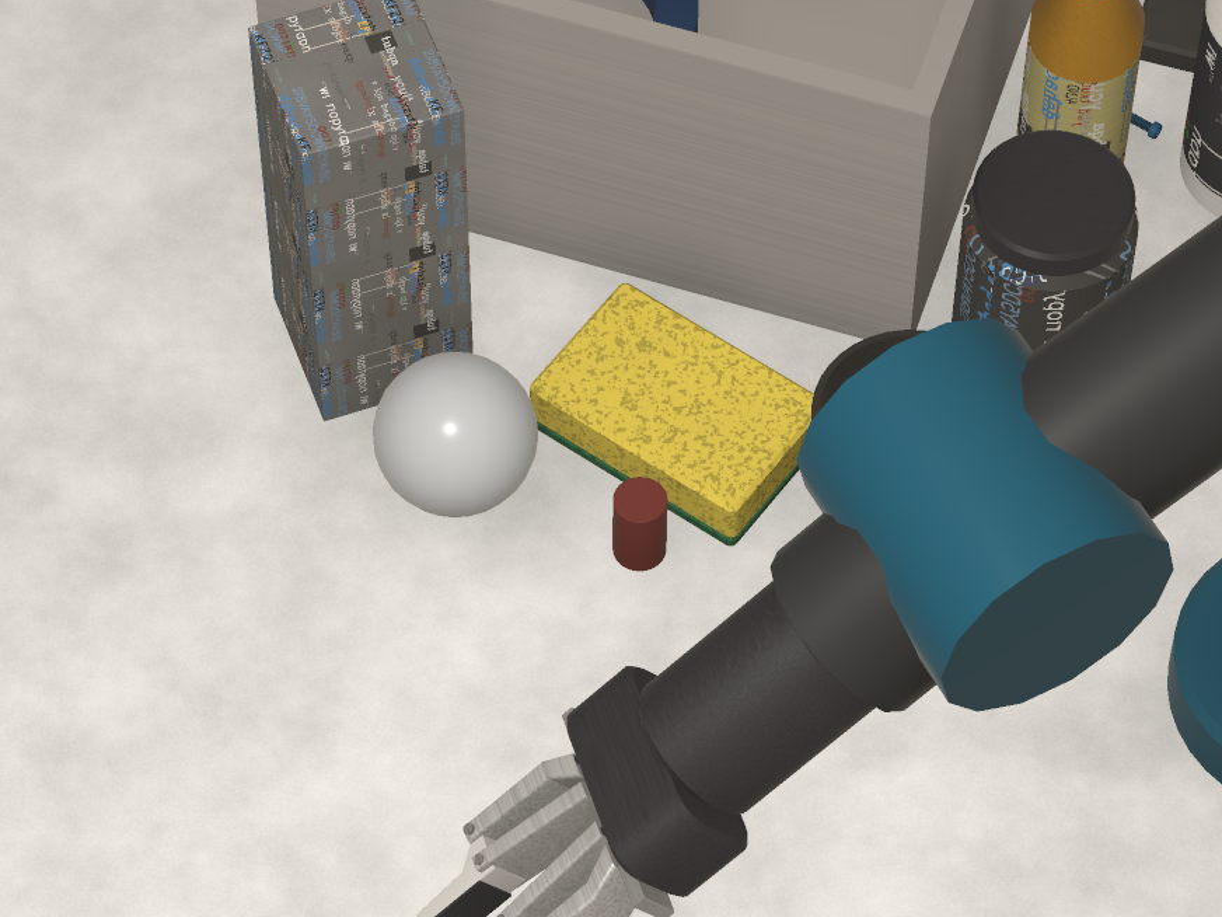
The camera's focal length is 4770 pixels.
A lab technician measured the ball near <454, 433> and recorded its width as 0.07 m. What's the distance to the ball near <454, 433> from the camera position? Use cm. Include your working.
Actual size = 7.0 cm (your figure)
Edge pixels: (373, 434), (537, 434)
Size in the image = 537 - 373 = 164 px
Distance = focal length * actual size / size in the image = 4770 * 7.0 / 164 = 203.6 cm
